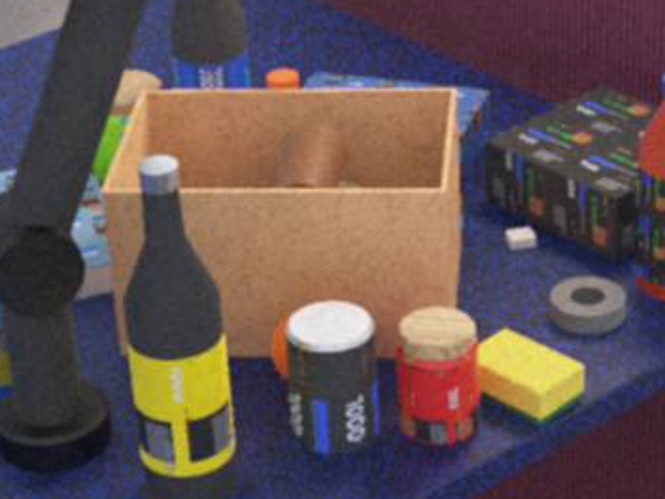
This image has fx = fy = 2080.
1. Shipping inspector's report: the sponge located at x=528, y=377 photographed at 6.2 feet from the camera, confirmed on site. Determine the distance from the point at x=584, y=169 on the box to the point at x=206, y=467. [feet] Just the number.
1.9
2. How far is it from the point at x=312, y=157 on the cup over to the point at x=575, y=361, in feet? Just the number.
1.1
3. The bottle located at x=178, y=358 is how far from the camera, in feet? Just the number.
5.6
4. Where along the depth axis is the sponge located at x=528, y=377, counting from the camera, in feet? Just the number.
6.2
